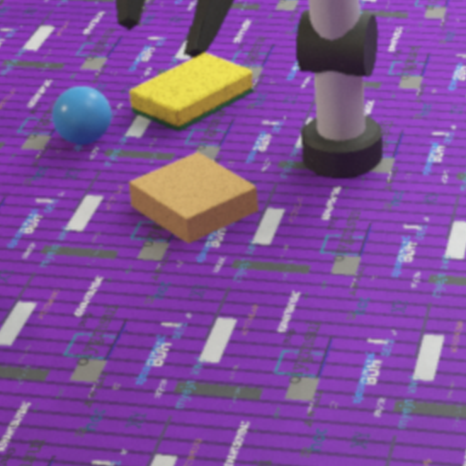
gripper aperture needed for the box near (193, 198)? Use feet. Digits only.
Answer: 0.3
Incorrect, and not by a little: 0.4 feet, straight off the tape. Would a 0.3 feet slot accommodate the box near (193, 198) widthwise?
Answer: no
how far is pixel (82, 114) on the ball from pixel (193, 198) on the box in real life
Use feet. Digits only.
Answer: 0.8
